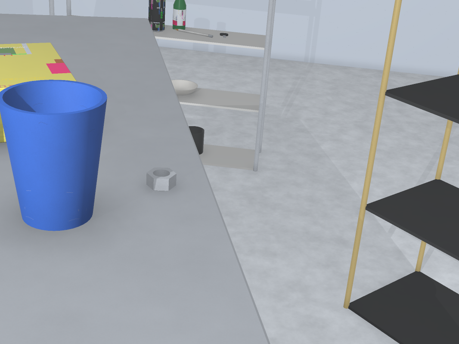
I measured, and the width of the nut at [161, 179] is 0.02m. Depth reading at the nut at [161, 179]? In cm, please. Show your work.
Physical size = 2.0 cm, as given
Endpoints: (146, 179), (175, 179)
Size in pixels = 175 − 146 = 29 px
Focal length ≈ 700 px
Distance = focal length × physical size ÷ size in pixels = 700 × 2.0 ÷ 29 = 48.3 cm
